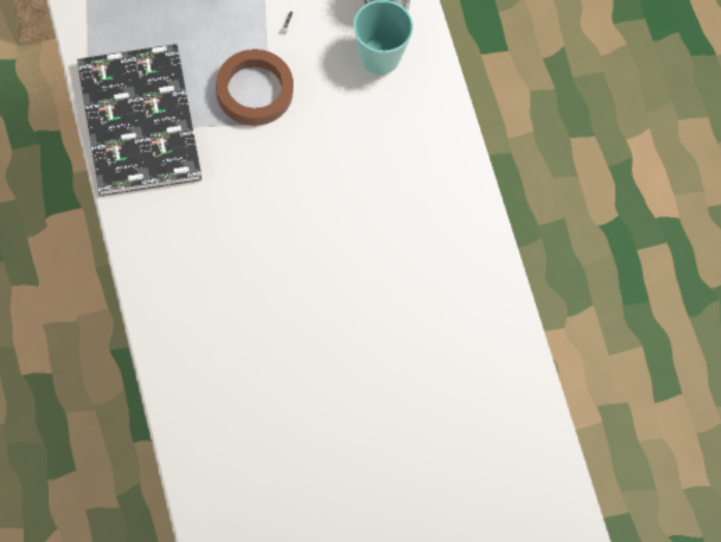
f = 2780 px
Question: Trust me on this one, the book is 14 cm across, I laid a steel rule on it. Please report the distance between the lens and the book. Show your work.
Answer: Real size = 14.0 cm, as given
Opposite edges: (88, 128), (188, 111)
Apparent size = √((188 - 88)² + (128 - 111)²) = 101 px
Depth = focal length × real size / apparent size = 2780 × 14.0 / 101 = 385.3 cm
